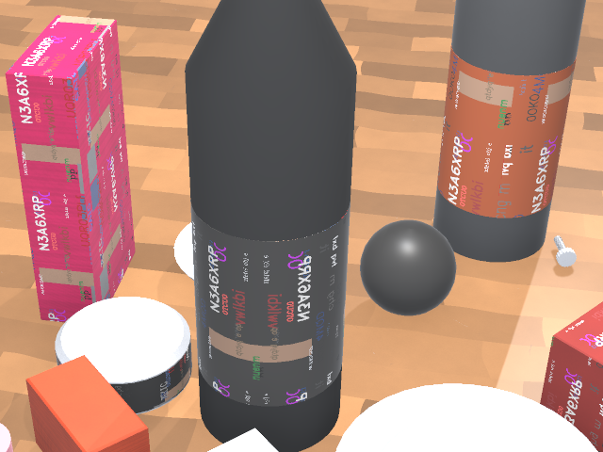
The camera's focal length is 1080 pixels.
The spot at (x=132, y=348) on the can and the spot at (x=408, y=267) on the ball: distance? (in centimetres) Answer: 18.9 centimeters
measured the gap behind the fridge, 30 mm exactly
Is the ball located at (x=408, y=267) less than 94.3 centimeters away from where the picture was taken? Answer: yes
